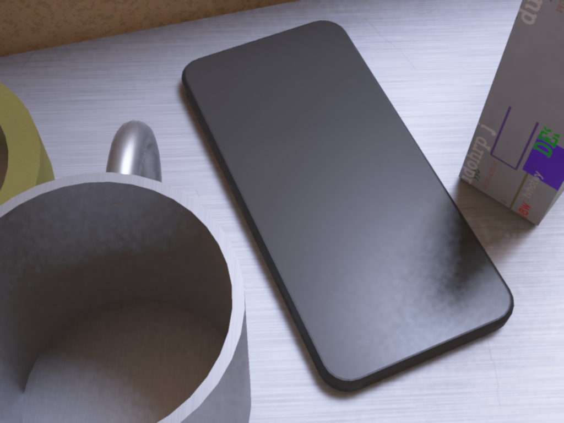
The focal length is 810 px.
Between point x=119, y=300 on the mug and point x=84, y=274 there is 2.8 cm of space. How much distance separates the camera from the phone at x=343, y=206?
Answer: 32.1 cm.
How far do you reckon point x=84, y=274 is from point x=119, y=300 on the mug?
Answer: 2.8 cm.
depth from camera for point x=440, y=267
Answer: 30.7 cm.
